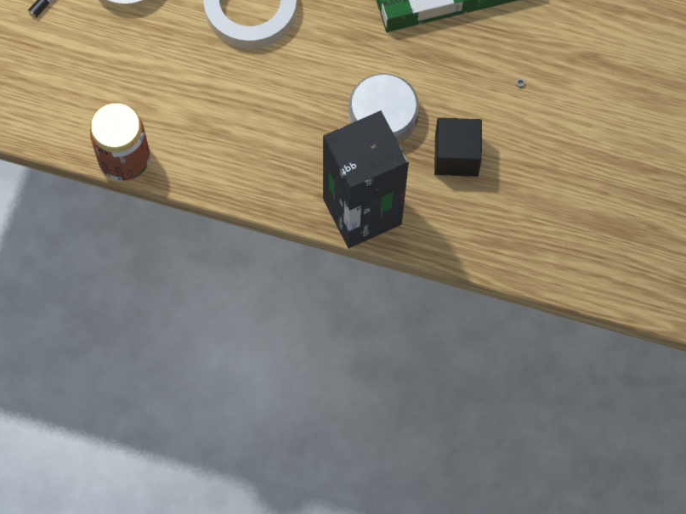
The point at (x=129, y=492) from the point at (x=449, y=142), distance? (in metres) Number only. 0.84
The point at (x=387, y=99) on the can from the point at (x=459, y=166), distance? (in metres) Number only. 0.12
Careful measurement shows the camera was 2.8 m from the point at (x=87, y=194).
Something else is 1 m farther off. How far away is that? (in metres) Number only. 3.8
